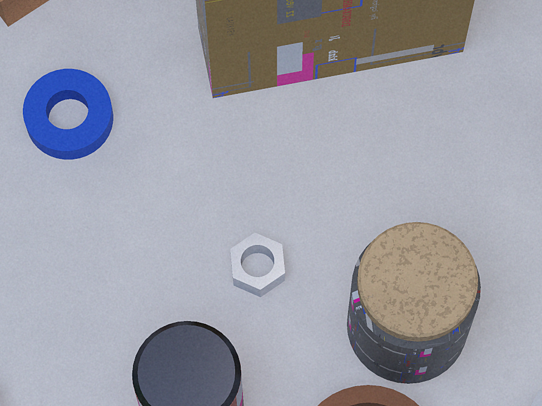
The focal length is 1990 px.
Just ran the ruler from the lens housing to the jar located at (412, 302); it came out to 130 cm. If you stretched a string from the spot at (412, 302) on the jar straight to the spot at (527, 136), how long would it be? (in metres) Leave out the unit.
0.22
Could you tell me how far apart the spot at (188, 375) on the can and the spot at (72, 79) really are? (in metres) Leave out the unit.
0.28
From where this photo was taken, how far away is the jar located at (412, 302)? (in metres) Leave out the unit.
1.3
